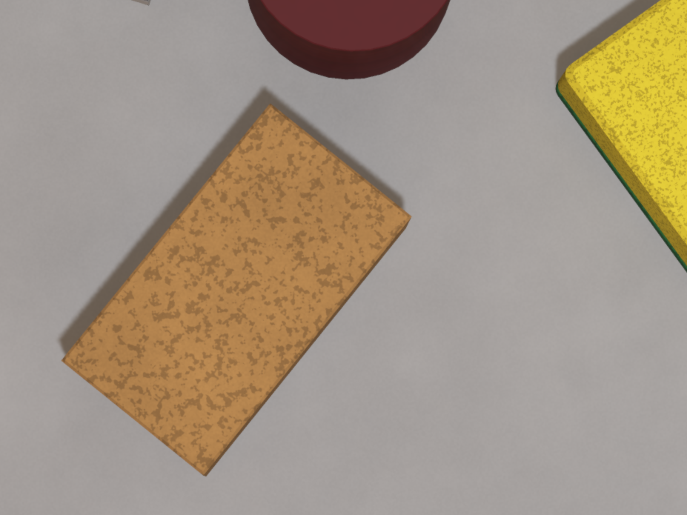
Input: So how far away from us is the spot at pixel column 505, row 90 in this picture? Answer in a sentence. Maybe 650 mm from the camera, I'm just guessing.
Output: I'd estimate 816 mm.
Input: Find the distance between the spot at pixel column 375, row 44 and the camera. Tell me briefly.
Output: Estimated at 763 mm.
